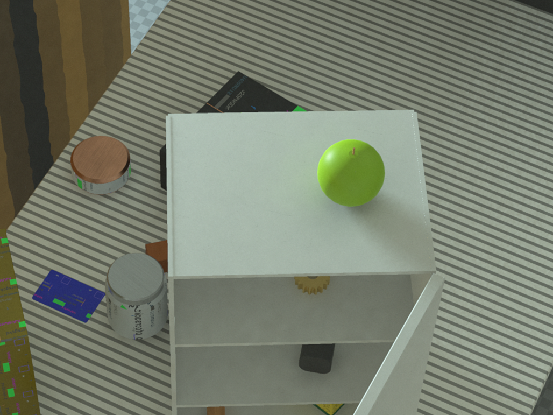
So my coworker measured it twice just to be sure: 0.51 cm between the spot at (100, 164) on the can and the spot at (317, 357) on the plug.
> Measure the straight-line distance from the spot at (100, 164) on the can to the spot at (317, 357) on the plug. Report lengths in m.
0.51 cm can't be right. It looks like about 0.51m.
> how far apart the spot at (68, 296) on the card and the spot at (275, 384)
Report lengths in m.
roughly 0.38m
